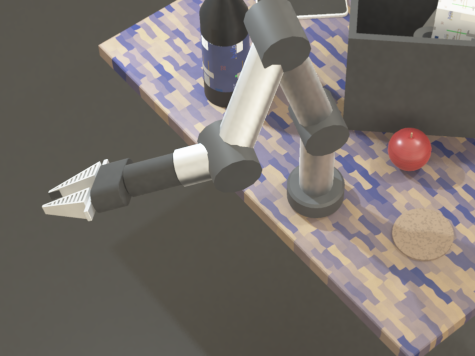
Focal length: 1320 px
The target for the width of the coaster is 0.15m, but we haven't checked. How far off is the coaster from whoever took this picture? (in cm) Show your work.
Physical size ≈ 9.3 cm
Edge pixels: (392, 234), (453, 234)
Size in pixels = 453 - 392 = 61 px
Distance = focal length * physical size / size in pixels = 1320 * 9.3 / 61 = 201.2 cm
